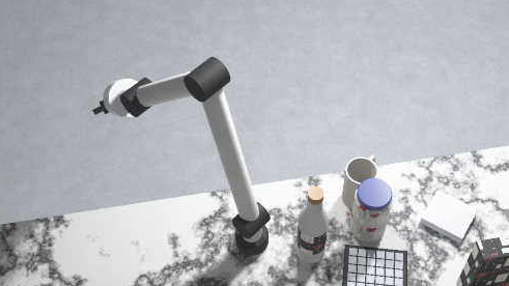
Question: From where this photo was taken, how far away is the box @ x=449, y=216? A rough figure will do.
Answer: Somewhere near 1.6 m.

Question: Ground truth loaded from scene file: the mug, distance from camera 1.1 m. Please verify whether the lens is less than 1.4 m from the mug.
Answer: Yes

